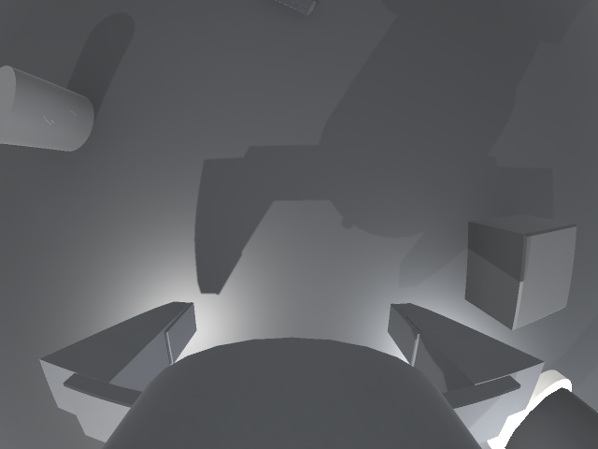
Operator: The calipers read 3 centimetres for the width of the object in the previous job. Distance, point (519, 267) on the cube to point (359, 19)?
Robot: 13.5 centimetres.
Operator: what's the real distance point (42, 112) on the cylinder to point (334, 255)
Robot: 14.3 centimetres.
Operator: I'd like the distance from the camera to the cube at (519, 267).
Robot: 9.2 centimetres.
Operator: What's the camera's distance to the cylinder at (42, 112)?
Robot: 7.6 centimetres.
